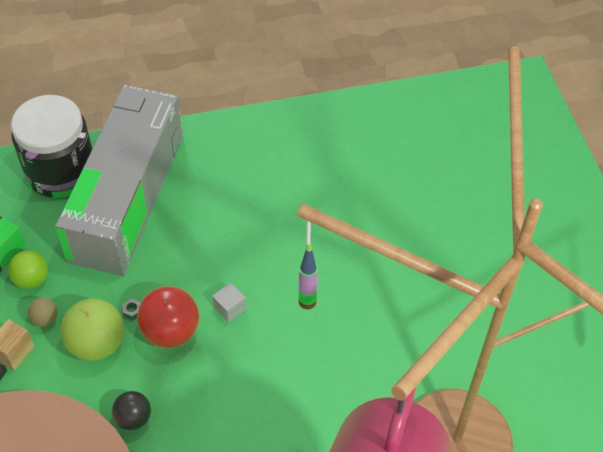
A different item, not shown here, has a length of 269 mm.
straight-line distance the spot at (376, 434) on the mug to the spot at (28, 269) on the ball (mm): 548
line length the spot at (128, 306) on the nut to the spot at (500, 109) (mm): 538
